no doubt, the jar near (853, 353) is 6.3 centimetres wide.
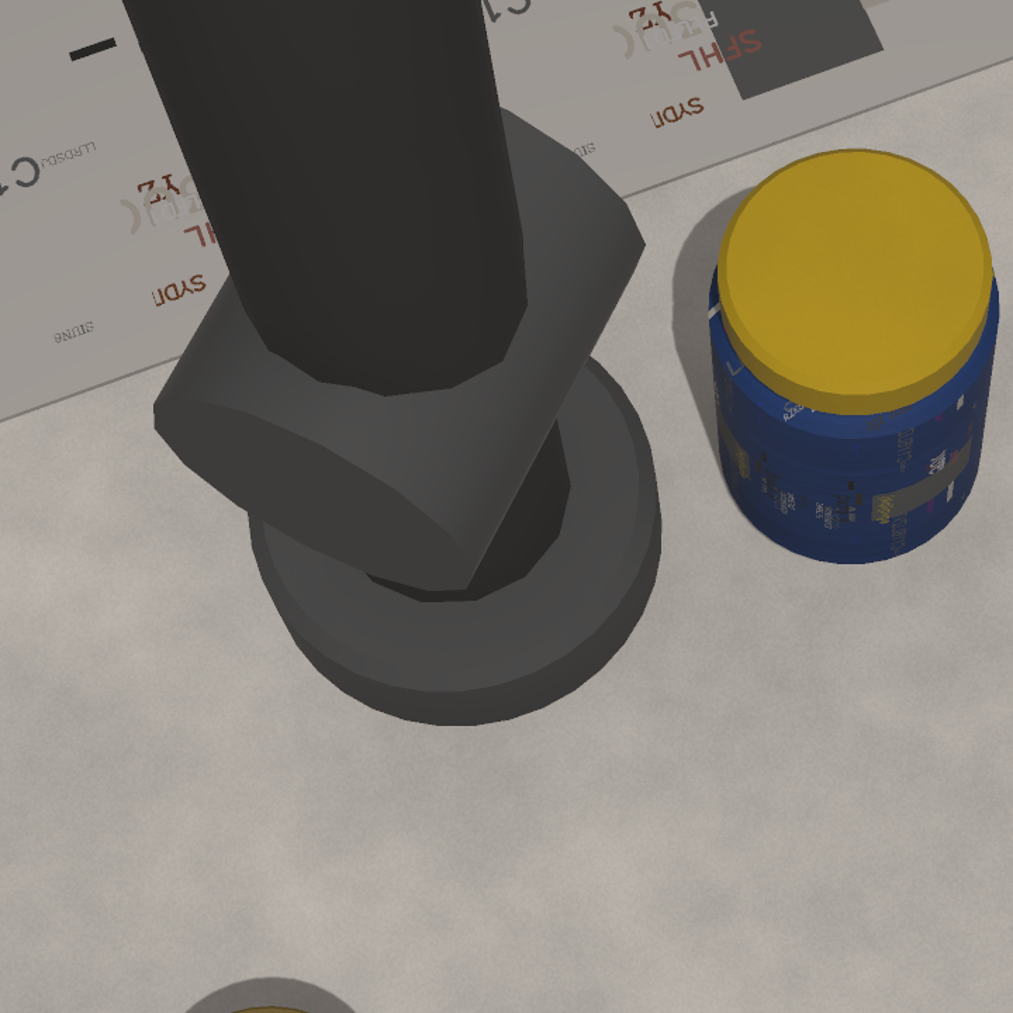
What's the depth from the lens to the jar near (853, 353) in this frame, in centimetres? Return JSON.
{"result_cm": 63.5}
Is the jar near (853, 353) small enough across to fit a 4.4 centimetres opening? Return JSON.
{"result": false}
